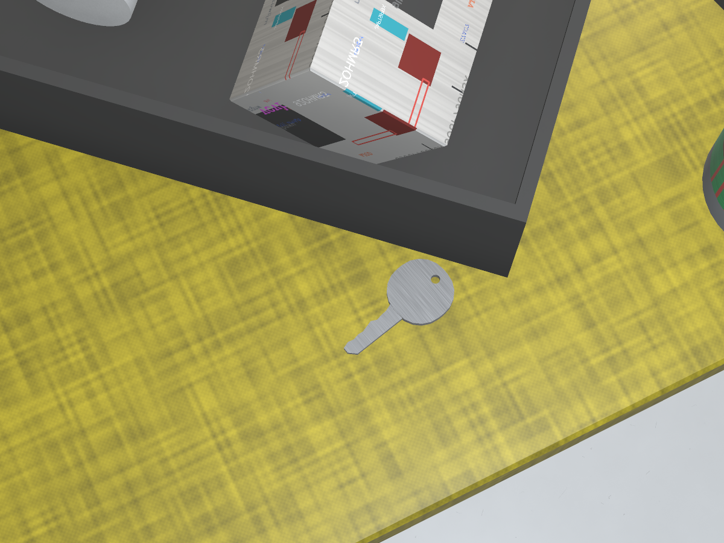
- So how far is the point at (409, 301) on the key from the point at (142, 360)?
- 11.7cm
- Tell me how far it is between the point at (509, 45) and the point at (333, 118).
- 11cm
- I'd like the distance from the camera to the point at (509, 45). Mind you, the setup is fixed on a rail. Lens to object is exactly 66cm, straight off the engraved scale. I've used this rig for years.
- 66cm
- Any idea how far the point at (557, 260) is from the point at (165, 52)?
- 20.3cm
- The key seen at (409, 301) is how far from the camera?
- 62.5cm
